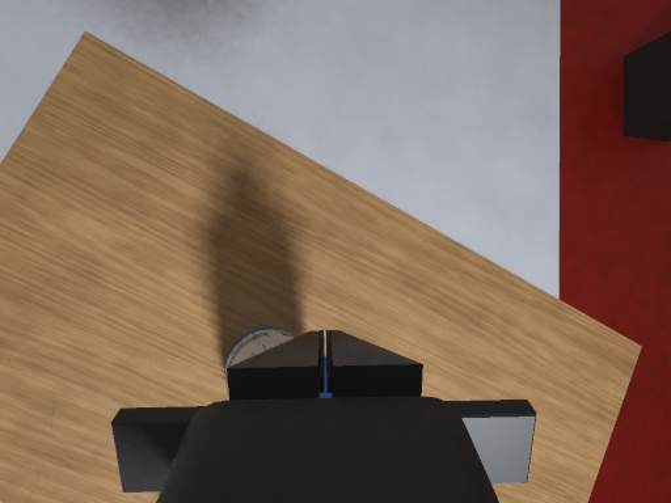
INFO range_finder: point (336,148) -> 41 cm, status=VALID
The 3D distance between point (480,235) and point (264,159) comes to 20.6 cm.
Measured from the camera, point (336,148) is 41 cm away.
